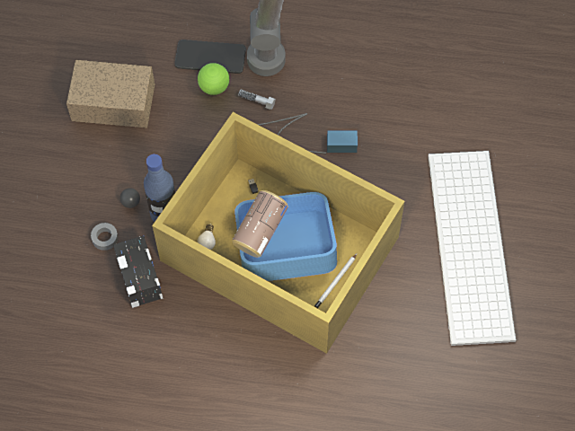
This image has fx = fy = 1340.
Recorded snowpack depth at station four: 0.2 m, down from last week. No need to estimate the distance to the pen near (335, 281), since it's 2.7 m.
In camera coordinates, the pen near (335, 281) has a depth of 2.7 m.
